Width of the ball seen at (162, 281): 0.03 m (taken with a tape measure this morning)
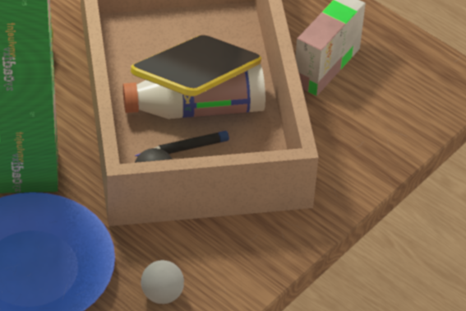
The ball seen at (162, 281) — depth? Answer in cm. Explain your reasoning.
Real span ≈ 3.0 cm (given)
Edge pixels: (141, 282), (183, 282)
Apparent span = 183 − 141 = 42 px
Focal length ≈ 1800 px
Distance from the camera = focal length × real span / apparent span = 1800 × 3.0 / 42 = 128.6 cm
